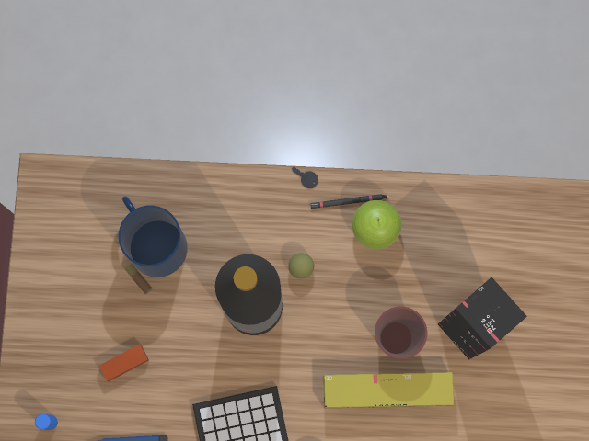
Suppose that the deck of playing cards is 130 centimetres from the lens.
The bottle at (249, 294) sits 152 centimetres from the camera.
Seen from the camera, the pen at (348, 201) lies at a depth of 182 centimetres.
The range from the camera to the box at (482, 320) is 159 centimetres.
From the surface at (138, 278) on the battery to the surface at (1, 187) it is 102 centimetres.
